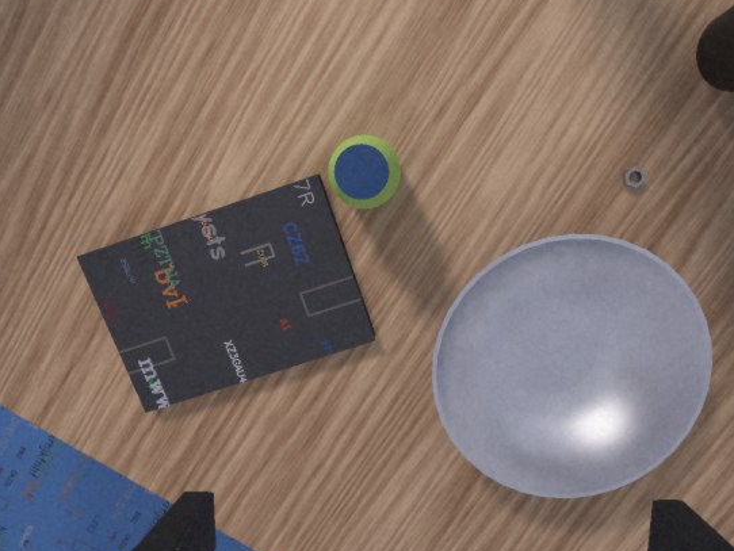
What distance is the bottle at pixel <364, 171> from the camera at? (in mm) 299 mm
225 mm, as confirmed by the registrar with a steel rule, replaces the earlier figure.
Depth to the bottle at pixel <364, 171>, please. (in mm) 225 mm
